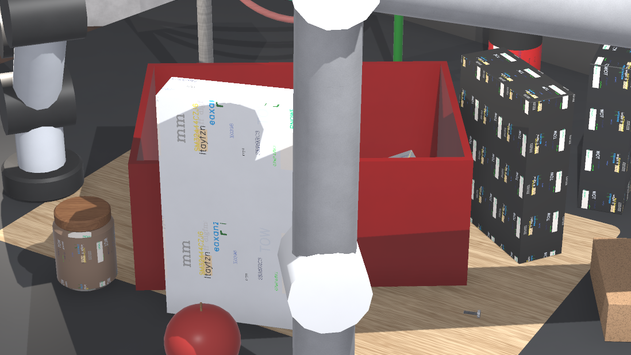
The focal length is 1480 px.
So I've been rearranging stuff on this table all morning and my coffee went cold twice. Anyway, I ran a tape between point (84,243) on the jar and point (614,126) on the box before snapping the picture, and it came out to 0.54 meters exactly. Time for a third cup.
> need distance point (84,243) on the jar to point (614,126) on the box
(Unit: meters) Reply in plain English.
A string stretched from point (84,243) on the jar to point (614,126) on the box would measure 0.54 meters.
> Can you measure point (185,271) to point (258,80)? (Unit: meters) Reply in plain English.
Straight-line distance, point (185,271) to point (258,80): 0.29 meters.
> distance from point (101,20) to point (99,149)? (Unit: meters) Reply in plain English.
A straight line from point (101,20) to point (99,149) would be 2.15 meters long.
